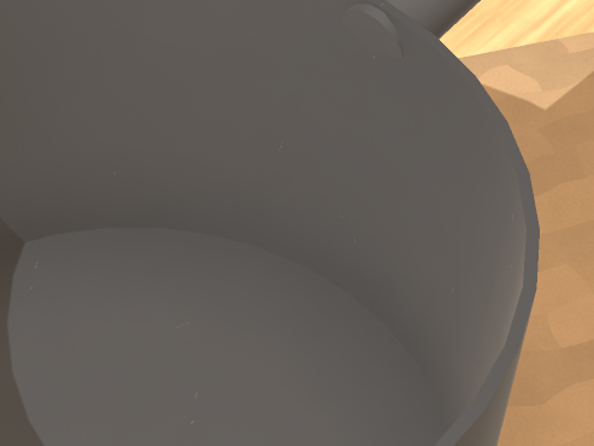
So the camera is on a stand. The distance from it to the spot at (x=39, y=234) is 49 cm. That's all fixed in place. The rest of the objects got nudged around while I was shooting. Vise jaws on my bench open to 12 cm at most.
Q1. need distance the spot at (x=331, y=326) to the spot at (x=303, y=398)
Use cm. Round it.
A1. Approximately 3 cm

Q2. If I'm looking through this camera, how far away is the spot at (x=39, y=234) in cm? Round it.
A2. 49 cm

